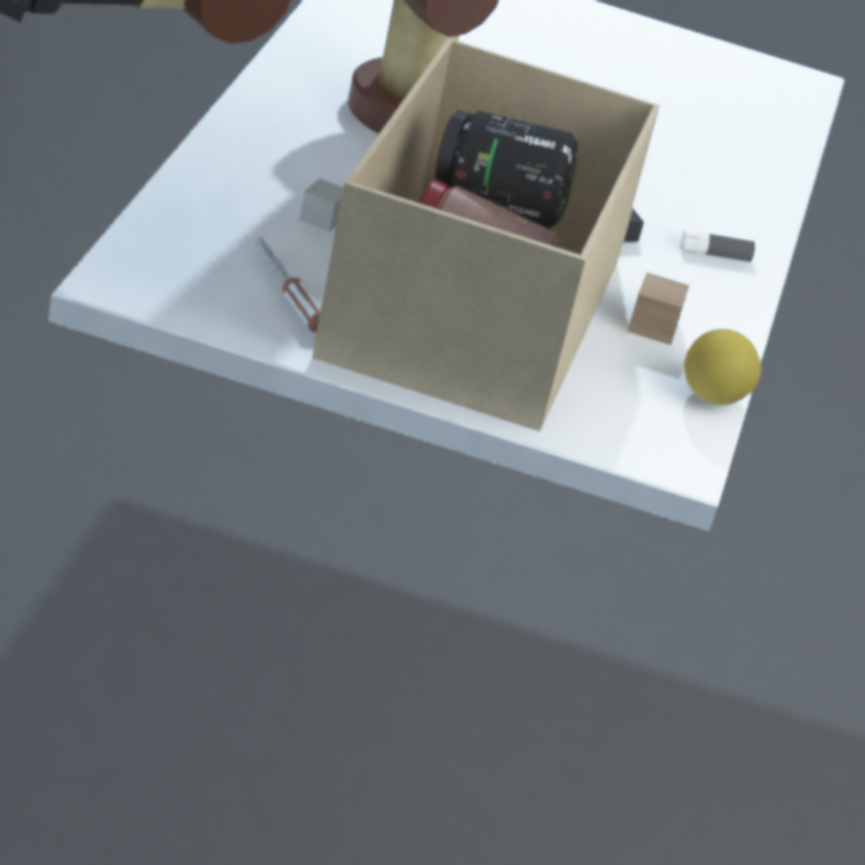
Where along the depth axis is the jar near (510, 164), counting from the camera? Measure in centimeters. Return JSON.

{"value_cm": 190}

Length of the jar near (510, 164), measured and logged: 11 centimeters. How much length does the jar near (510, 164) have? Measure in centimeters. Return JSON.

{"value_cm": 11}

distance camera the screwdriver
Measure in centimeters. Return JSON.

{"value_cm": 180}

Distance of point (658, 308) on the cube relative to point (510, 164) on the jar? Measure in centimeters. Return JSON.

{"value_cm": 18}

